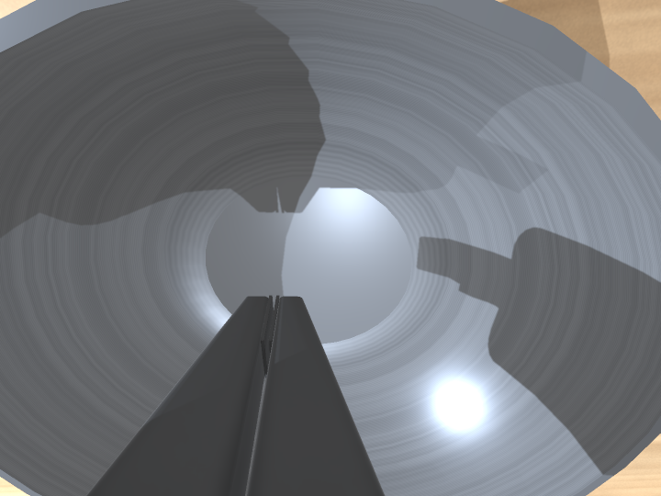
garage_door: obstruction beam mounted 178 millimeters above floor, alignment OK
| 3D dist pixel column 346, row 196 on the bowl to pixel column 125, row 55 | 70 millimeters |
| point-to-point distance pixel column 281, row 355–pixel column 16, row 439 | 89 millimeters |
